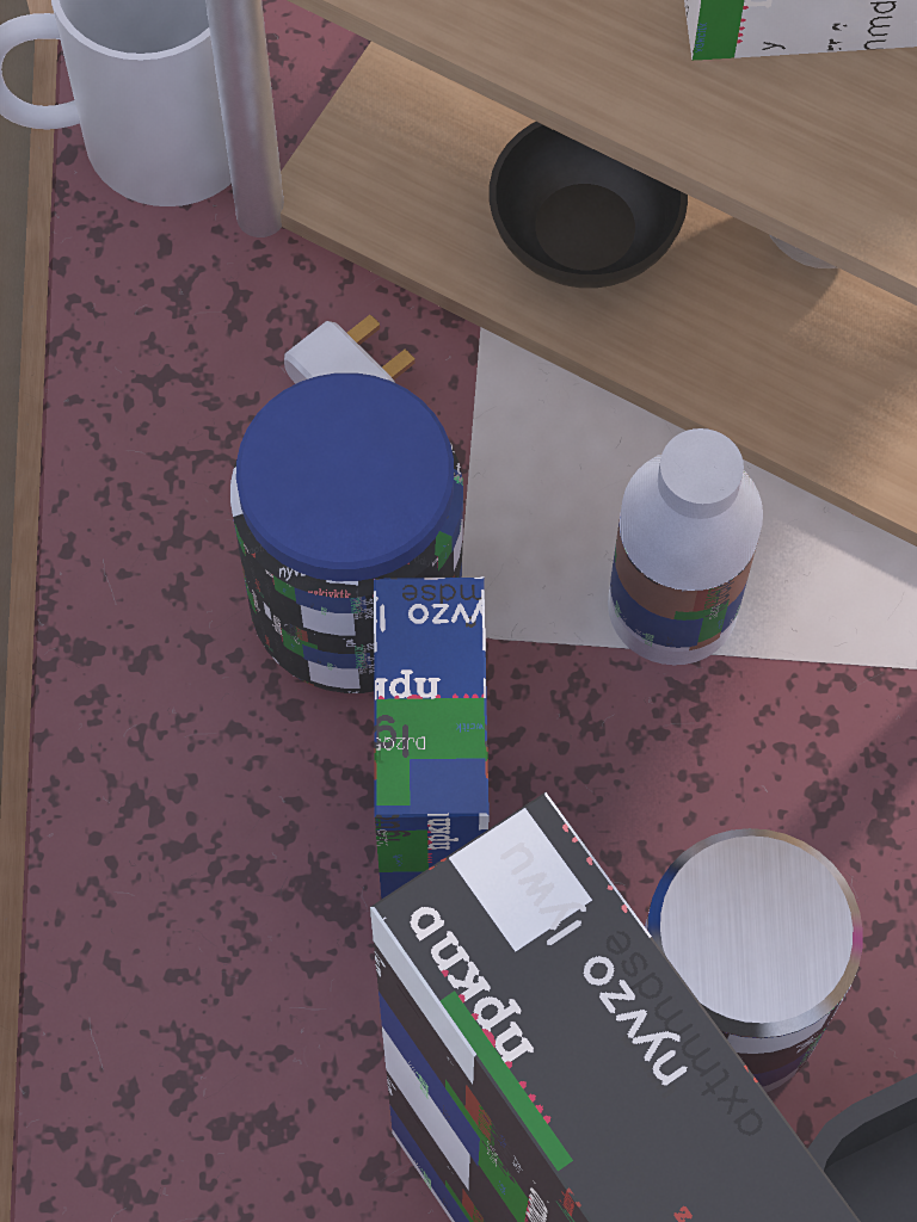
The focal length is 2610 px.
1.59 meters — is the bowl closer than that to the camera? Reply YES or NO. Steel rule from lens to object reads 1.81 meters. NO.
